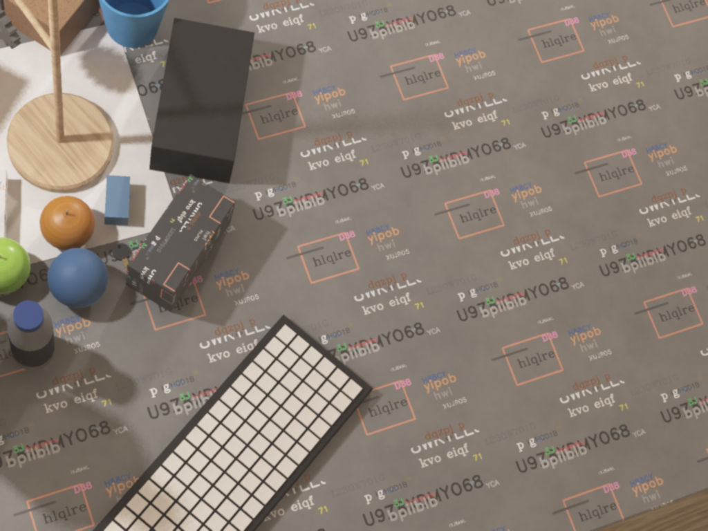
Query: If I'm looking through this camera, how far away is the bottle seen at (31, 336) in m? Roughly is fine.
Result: Approximately 1.5 m.
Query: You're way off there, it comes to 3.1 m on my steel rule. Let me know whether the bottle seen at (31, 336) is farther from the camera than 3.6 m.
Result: nope
